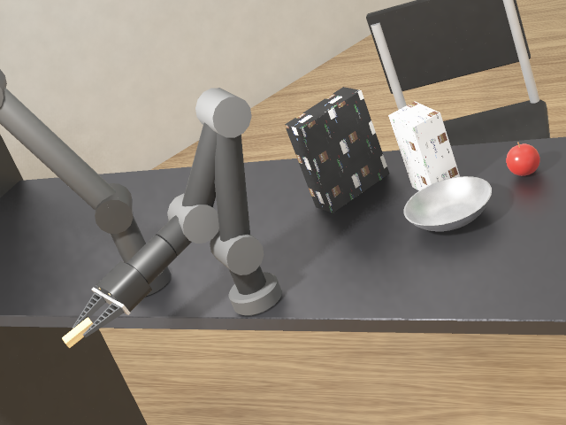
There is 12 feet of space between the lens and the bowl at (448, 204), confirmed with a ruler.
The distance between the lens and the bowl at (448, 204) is 12 feet.
